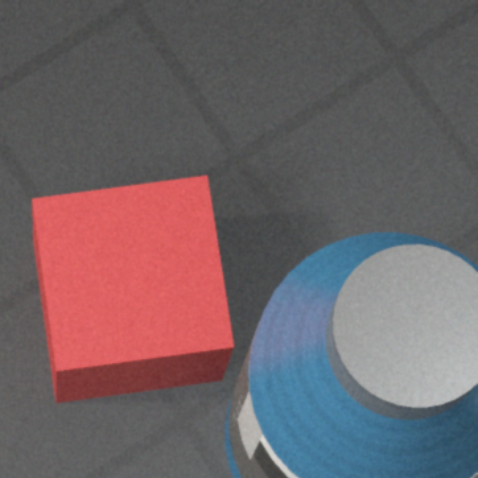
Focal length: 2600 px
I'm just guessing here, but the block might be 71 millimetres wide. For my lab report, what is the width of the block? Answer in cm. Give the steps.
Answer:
Distance: about 55.3 cm
Opposite edges: (42, 301), (222, 276)
Size in the image = sqrt((222 - 42)^2 + (301 - 276)^2) = 182 px
Actual size = distance * size in the image / focal length = 55.3 * 182 / 2600 = 3.9 cm
